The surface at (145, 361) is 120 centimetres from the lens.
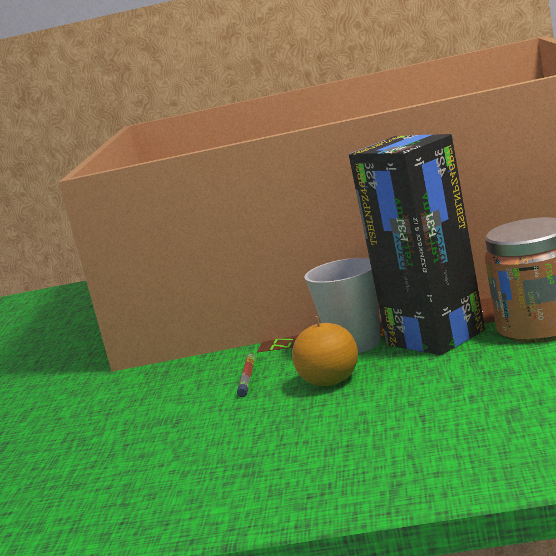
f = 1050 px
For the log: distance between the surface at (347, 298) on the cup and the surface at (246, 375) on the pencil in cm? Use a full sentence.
Going straight from the surface at (347, 298) on the cup to the surface at (246, 375) on the pencil covers 13 centimeters.
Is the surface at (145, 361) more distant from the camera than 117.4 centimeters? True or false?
True.
